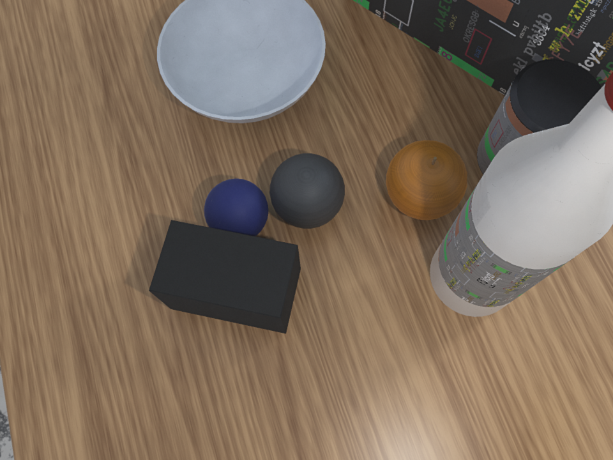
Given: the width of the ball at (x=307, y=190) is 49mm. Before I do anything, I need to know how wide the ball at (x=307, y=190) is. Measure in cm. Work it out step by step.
Physical span = 4.9 cm (as stated)
Answer: 4.9 cm
